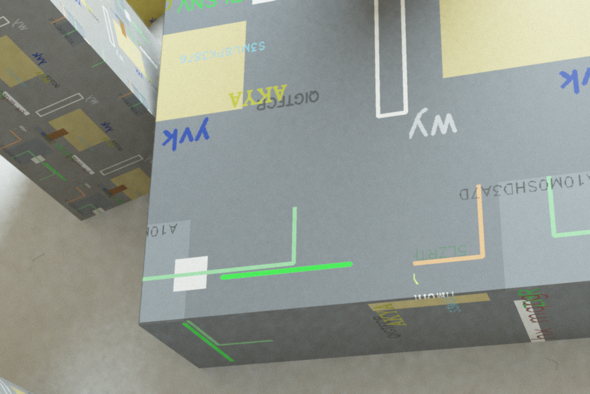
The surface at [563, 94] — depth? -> Its depth is about 42.8 cm.
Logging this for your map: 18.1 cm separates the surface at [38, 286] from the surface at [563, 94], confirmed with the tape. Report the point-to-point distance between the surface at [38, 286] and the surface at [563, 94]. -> No need to estimate: it's 18.1 cm.
